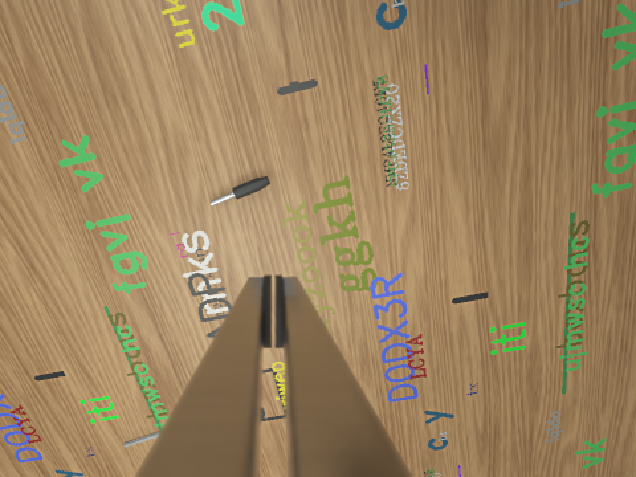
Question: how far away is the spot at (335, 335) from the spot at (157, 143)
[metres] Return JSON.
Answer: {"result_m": 0.191}

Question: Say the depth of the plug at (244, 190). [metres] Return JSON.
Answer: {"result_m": 0.249}

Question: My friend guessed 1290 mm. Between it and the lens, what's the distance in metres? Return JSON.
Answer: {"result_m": 0.249}

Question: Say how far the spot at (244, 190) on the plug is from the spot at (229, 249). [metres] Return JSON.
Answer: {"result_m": 0.048}

